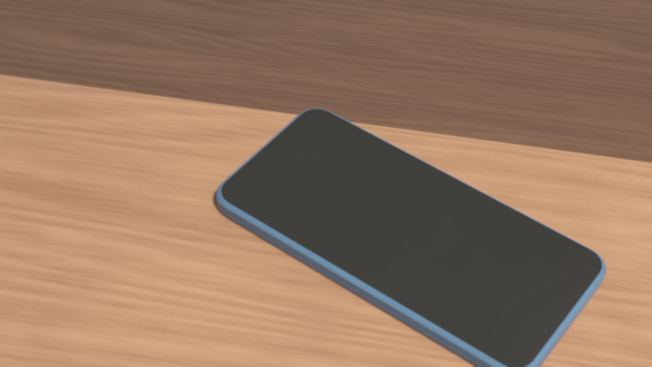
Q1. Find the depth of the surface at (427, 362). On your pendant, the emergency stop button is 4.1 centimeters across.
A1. The depth is 44.3 centimeters.

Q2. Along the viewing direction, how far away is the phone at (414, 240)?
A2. That's 47.3 centimeters.

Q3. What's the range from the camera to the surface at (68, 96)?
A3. 53.9 centimeters, roughly.

